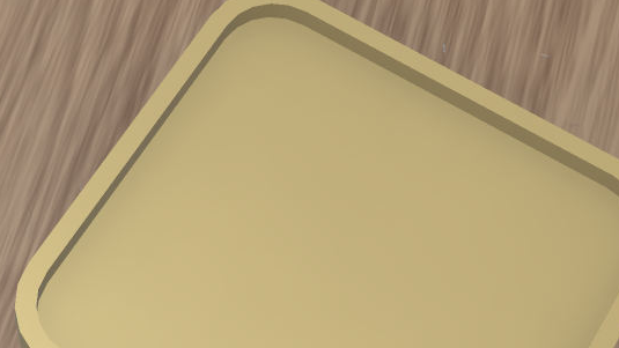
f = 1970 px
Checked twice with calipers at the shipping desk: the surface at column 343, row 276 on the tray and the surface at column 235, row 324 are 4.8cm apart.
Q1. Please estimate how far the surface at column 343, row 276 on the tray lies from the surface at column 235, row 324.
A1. 4.8cm

